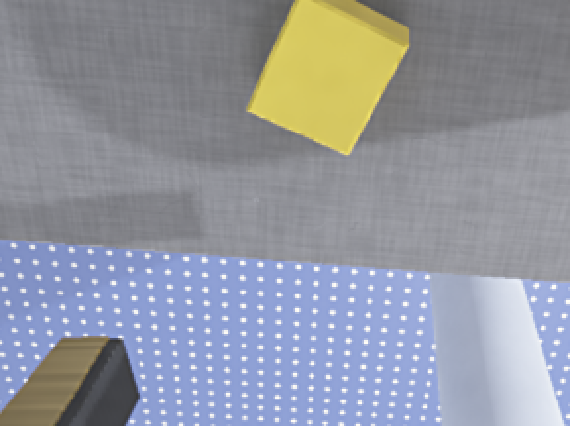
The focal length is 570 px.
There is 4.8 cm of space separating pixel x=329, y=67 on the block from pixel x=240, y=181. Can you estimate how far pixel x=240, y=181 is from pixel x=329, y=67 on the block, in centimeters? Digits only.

4.8

